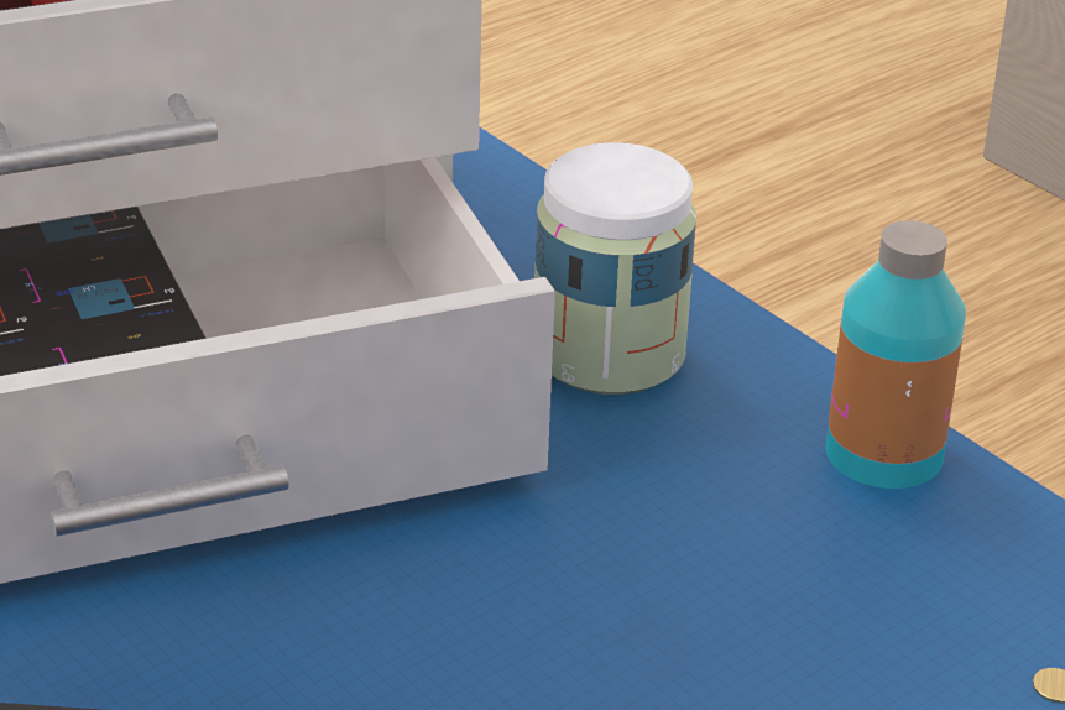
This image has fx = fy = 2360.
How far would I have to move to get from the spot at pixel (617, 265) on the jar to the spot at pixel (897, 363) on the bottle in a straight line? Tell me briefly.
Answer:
14.3 cm
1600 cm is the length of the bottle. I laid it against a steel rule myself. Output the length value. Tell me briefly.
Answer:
It looks closer to 13.1 cm, so I'd double-check that 1600 cm.
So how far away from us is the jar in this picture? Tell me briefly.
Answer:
The camera is 114.2 cm from the jar.
